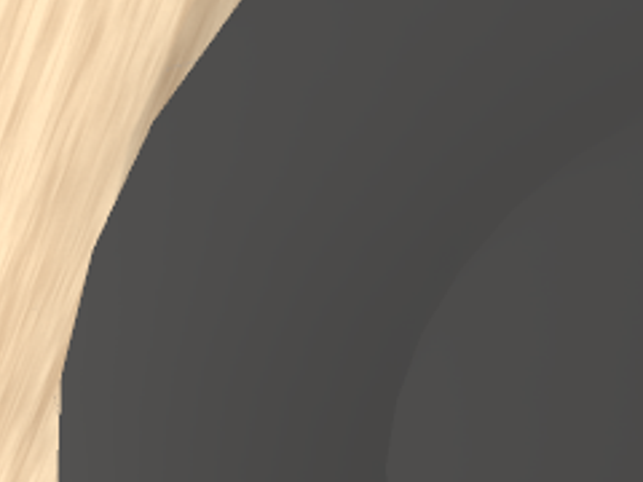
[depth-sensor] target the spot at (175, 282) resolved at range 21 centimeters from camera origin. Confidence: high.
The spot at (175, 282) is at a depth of 21 centimeters.
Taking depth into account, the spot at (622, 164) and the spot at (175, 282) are 7.4 centimeters apart.
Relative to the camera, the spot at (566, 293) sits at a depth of 22.2 centimeters.
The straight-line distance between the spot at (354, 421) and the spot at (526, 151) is 5.6 centimeters.
